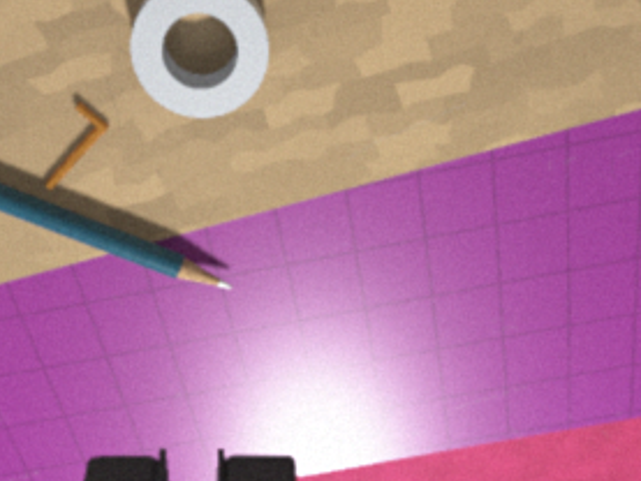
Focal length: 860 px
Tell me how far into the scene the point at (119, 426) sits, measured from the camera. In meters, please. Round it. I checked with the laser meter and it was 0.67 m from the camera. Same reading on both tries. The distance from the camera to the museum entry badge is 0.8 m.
0.67
